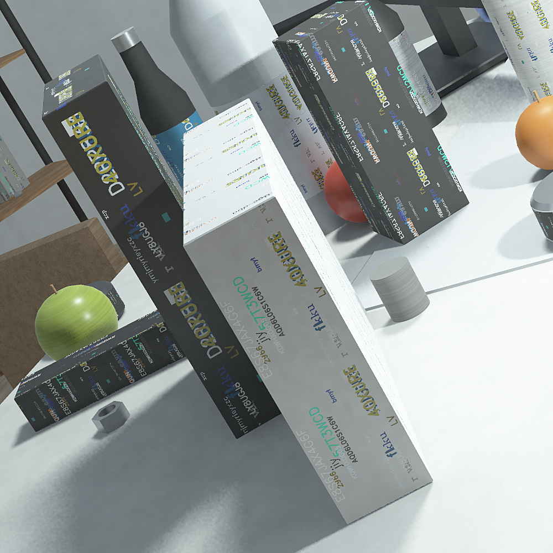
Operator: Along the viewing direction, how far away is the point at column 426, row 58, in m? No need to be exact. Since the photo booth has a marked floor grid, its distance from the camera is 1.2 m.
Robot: 1.2
